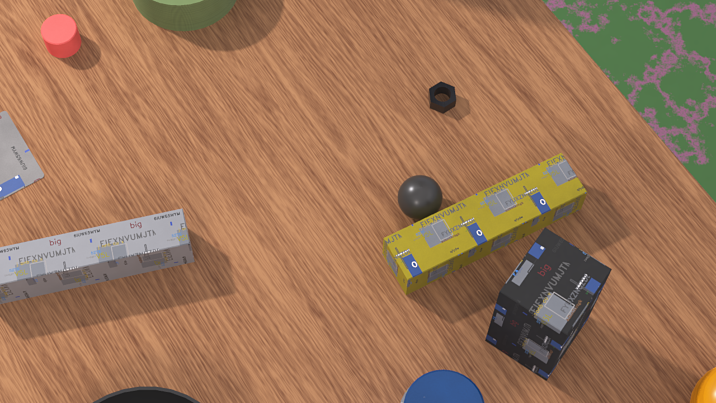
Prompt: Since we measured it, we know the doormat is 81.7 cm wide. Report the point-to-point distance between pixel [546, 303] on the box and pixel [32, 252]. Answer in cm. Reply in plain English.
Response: Measured in 3D, the distance from pixel [546, 303] on the box to pixel [32, 252] is 46.4 cm.

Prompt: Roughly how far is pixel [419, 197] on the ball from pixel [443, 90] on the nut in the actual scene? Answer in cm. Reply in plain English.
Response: Going straight from pixel [419, 197] on the ball to pixel [443, 90] on the nut covers 14 cm.

